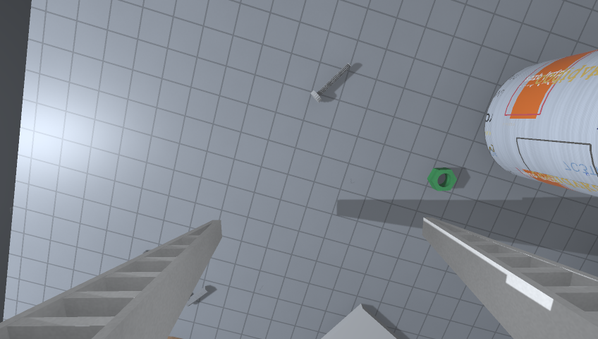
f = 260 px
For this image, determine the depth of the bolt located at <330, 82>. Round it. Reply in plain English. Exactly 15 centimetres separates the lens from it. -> The bolt located at <330, 82> has a depth from the camera of 15 centimetres.
